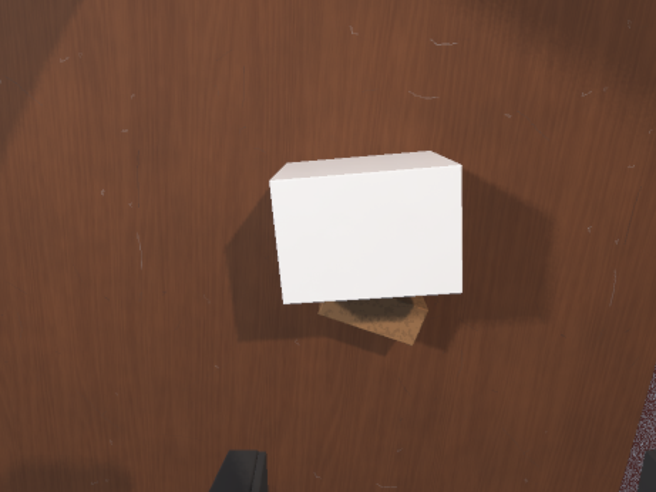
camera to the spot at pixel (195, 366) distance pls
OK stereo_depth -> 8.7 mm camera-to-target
Roughly 391 mm. The 8.7 mm figure must have the wrong number or unit.
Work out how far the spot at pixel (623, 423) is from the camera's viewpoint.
The depth is 396 mm.
